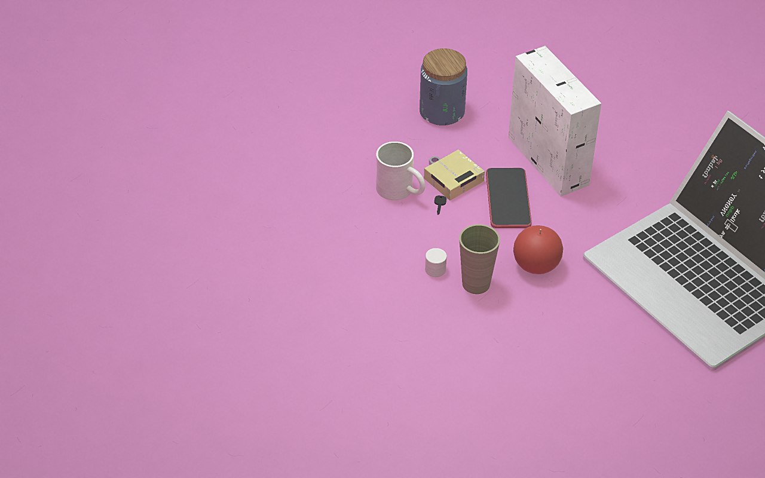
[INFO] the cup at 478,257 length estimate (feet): 0.4
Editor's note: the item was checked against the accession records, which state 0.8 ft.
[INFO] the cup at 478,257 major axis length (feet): 0.8
